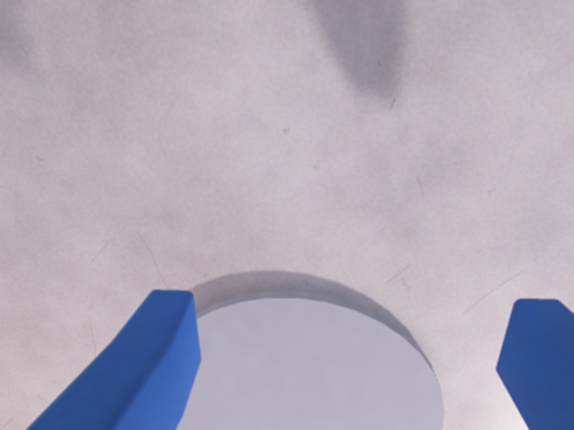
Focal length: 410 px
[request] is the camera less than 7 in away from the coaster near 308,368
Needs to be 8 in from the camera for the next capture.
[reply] Yes
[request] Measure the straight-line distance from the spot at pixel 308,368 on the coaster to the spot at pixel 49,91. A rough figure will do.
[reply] Around 4 in
